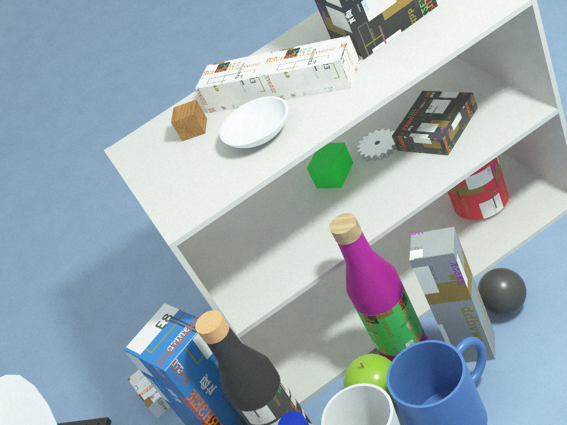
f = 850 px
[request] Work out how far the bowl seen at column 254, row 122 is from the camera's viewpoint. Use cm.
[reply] approx. 93.7 centimetres
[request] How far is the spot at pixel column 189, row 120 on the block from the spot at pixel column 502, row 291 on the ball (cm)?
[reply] approx. 40.8 centimetres
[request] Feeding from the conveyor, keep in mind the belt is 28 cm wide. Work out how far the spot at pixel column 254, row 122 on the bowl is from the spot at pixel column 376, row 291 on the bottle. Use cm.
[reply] approx. 22.8 centimetres
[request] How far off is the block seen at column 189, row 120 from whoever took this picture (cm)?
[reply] approx. 95.7 centimetres
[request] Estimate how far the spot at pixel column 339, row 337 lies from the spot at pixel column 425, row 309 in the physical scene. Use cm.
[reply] approx. 11.5 centimetres
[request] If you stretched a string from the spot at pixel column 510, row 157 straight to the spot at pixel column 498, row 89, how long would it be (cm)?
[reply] approx. 15.8 centimetres
